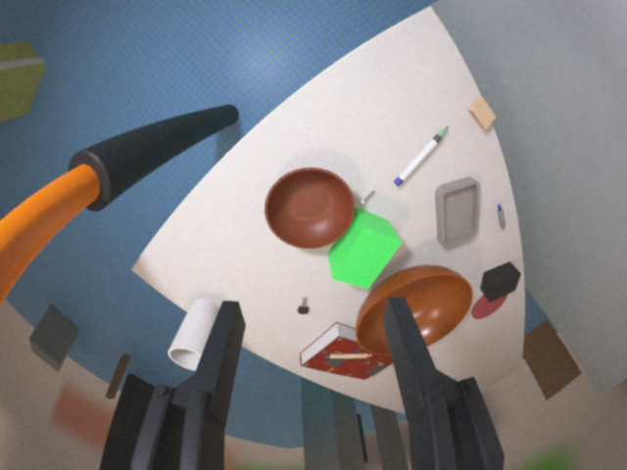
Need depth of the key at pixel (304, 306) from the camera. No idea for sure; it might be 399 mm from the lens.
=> Roughly 387 mm.
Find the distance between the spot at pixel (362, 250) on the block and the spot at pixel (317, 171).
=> Roughly 99 mm.
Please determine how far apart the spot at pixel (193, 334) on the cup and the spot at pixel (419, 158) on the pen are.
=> Roughly 373 mm.
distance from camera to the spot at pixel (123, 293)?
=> Roughly 1419 mm.
